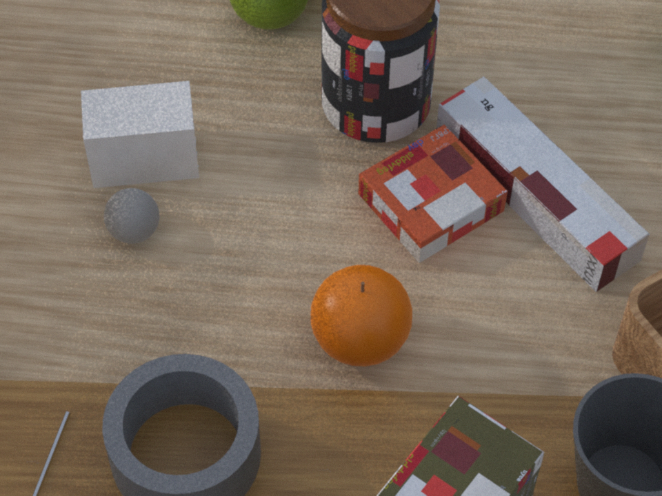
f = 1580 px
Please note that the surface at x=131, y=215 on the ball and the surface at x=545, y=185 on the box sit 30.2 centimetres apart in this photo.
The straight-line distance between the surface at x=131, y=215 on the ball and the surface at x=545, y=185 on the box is 30.2 centimetres.
